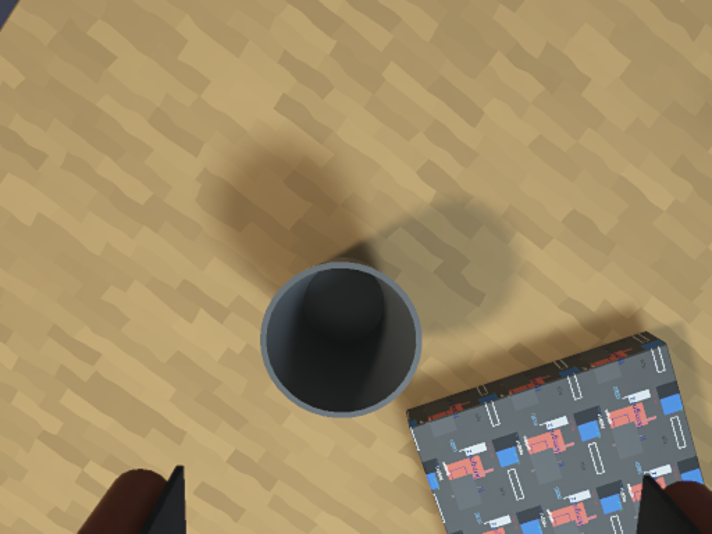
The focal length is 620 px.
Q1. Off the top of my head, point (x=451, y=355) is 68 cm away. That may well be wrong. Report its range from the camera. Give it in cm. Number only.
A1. 39

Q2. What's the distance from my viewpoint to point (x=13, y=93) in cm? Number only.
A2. 36.1

